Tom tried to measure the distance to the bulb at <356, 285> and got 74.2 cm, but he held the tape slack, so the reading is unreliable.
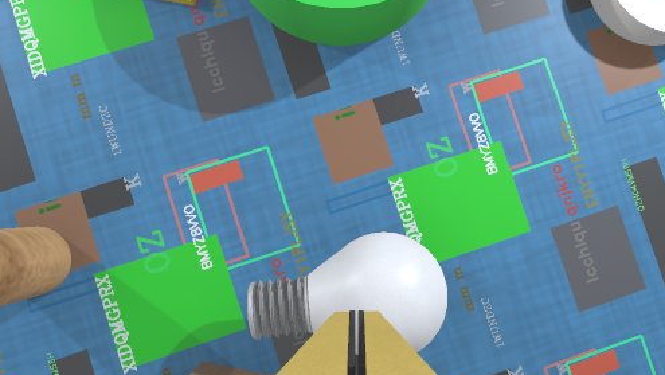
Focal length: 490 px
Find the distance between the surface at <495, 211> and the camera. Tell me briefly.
It's roughly 24.9 cm from the lens.
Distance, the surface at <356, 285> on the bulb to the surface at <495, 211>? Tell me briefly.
Roughly 9.5 cm in a straight line.
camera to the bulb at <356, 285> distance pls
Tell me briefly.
Roughly 19.7 cm from the viewpoint.
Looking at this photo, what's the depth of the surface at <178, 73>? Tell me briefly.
About 25.4 cm from the camera.
